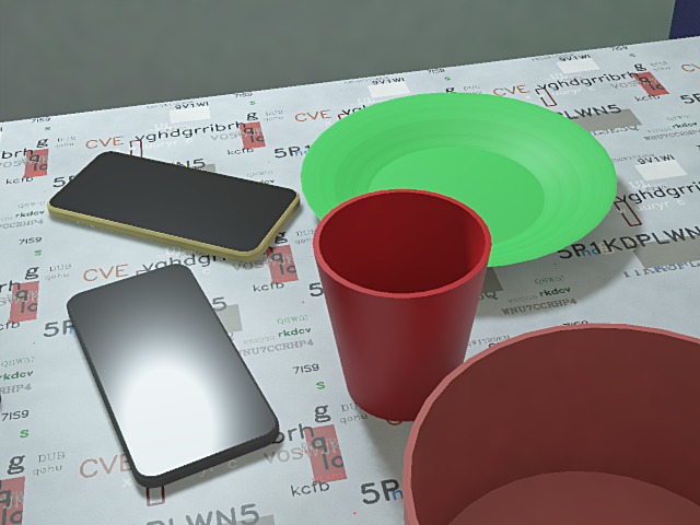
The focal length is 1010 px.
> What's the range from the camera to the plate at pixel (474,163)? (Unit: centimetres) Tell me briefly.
In camera coordinates, the plate at pixel (474,163) has a depth of 69.9 centimetres.
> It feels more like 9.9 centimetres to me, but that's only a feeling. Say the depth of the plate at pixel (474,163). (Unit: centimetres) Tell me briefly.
The plate at pixel (474,163) sits 69.9 centimetres from the camera.
